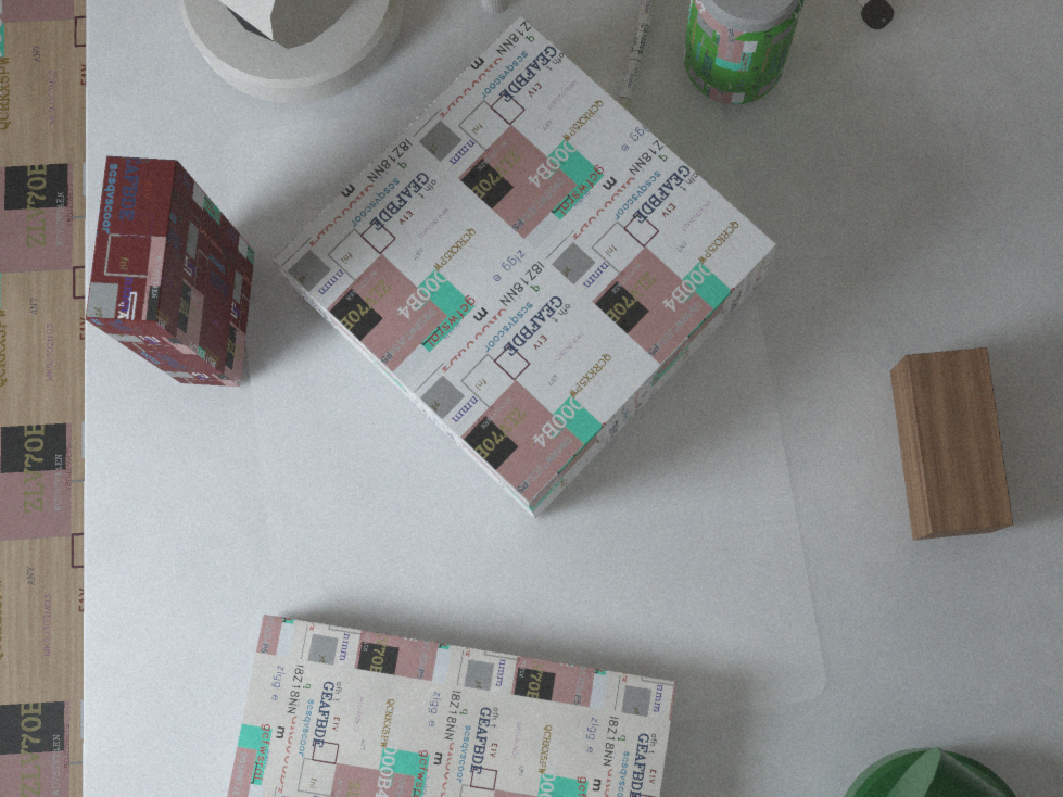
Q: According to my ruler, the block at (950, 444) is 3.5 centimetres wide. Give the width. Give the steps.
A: Physical size ≈ 3.5 cm (as stated)
There's nothing to calculate: the width is 3.5 cm.
